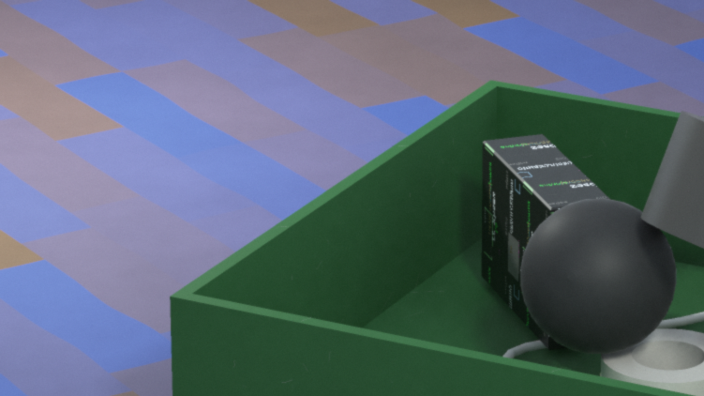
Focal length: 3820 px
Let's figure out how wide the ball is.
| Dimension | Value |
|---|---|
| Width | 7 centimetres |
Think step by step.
Physical span ≈ 7.0 cm (your figure)
There's nothing to calculate: the width is 7.0 cm.
